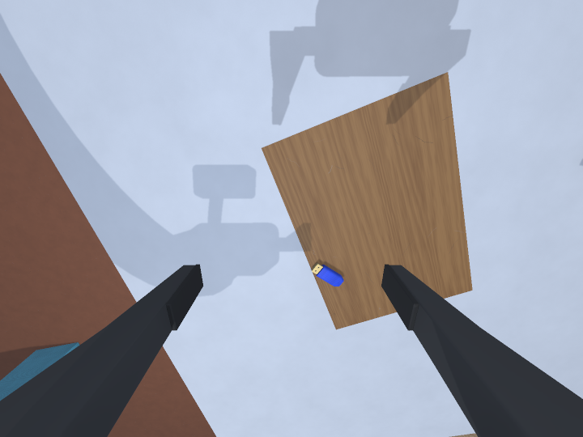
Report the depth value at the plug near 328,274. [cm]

29.7 centimeters

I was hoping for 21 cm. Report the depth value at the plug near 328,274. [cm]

29.7 centimeters

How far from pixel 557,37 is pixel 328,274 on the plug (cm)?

33.6 centimeters

